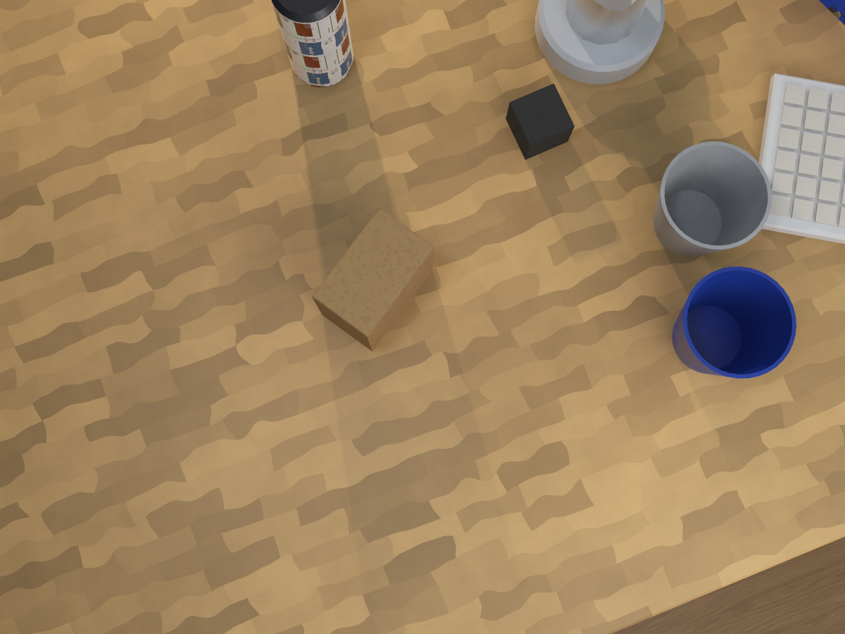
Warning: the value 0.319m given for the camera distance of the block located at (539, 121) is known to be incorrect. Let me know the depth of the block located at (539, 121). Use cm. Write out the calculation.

Real size ≈ 4.7 cm
Endpoints: (512, 133), (566, 110)
Size in pixels = √((566 - 512)² + (133 - 110)²) = 59 px
Focal length ≈ 1060 px
Distance from the camera = focal length · real size / size in pixels = 1060 · 4.7 / 59 = 84.4 cm
